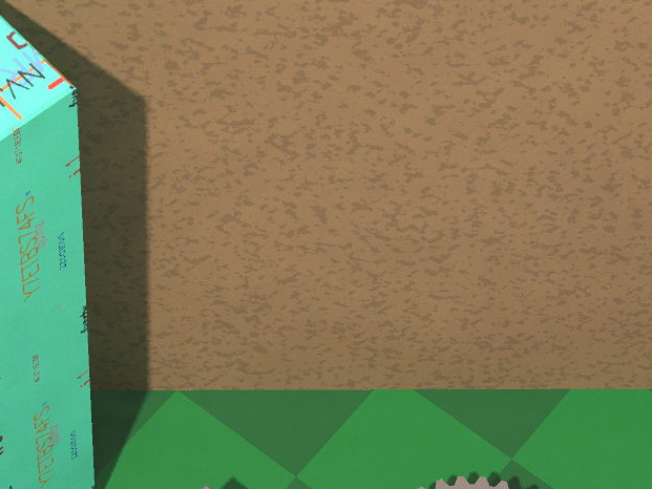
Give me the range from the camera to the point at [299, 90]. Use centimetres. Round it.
~54 cm.

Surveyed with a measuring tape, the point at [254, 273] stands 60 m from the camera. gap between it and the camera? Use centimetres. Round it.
Roughly 60 cm. The 60 m figure must have the wrong number or unit.

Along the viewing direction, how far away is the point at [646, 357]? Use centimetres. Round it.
~64 cm.

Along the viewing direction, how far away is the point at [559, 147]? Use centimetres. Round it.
~56 cm.

